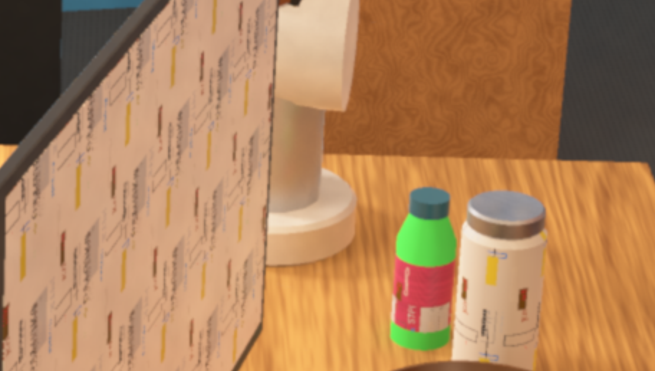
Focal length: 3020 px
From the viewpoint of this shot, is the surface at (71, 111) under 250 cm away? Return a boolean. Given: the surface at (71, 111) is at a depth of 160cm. true
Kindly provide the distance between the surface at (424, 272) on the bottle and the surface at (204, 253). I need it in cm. The vector from the surface at (424, 272) on the bottle to the surface at (204, 253) has a length of 45 cm.
